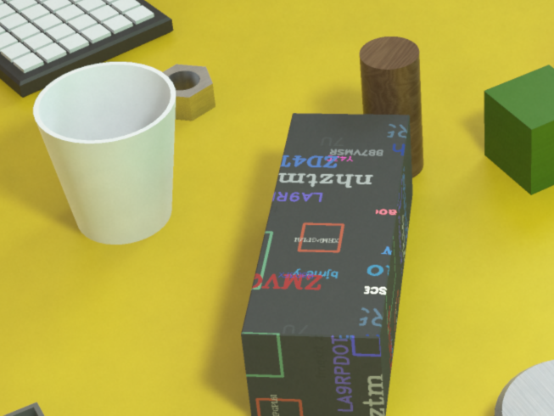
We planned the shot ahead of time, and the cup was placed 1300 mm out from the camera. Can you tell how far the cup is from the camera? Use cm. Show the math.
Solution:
Distance from the camera: about 130.0 cm (given)
So the depth is 130.0 cm.
